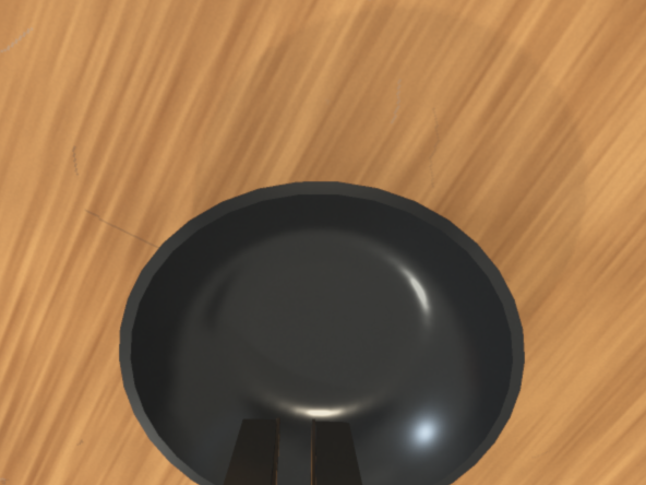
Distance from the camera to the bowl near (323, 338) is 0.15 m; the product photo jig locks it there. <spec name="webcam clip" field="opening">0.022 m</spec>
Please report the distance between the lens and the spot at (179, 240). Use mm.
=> The camera is 119 millimeters from the spot at (179, 240).
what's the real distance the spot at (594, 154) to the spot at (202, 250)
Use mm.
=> I get 90 millimeters.
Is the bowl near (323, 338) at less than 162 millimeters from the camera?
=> yes
